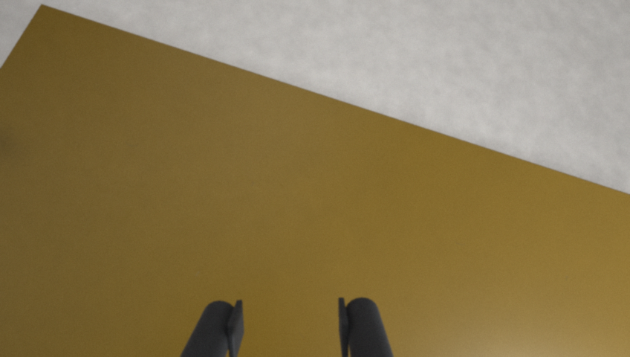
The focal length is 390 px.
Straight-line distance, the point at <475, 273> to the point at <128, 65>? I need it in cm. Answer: 33 cm
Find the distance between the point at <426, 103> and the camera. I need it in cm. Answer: 140.9 cm
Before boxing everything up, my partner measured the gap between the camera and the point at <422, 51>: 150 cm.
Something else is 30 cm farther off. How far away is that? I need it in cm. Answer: 180 cm
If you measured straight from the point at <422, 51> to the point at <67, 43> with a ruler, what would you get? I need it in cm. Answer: 138.5 cm
